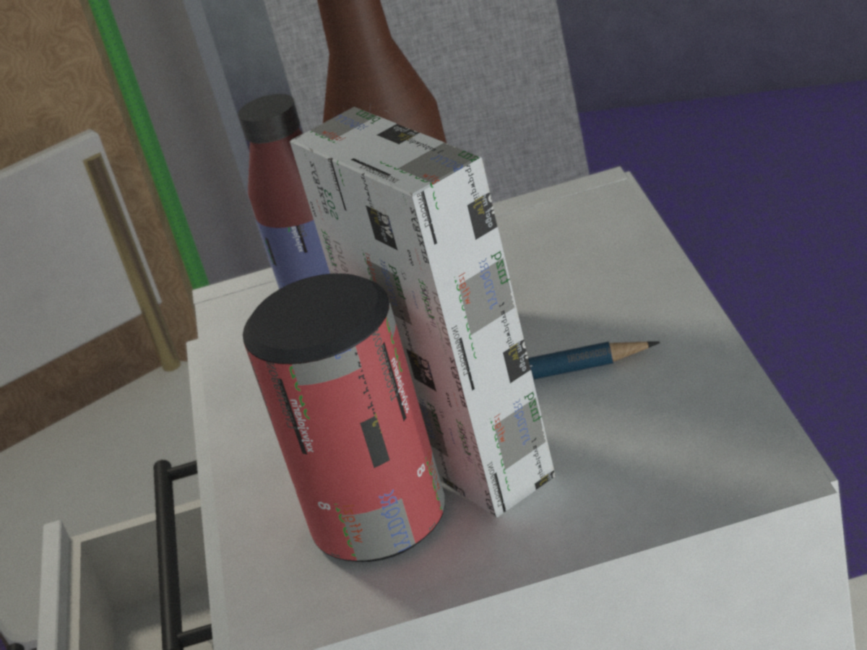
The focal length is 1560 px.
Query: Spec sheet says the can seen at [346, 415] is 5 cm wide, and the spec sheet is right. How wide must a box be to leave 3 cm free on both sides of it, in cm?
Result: 11 cm.
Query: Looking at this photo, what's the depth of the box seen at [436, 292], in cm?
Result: About 51 cm.
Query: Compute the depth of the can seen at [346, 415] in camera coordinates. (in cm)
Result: About 52 cm.
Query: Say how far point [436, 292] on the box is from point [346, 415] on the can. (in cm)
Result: About 5 cm.
